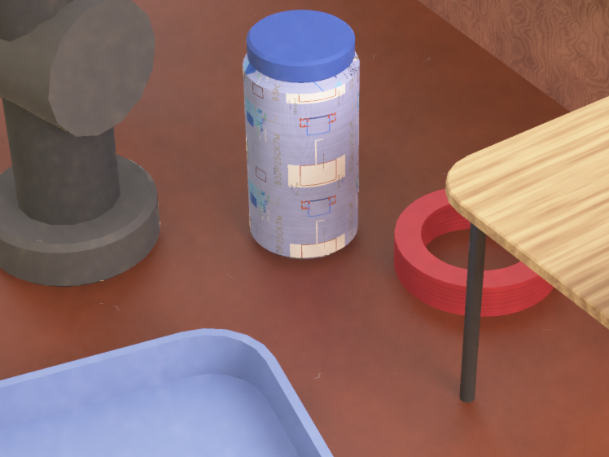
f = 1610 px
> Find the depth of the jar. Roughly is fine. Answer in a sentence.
Seen from the camera, the jar lies at a depth of 100cm.
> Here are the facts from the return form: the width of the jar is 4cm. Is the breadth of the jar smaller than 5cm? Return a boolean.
True
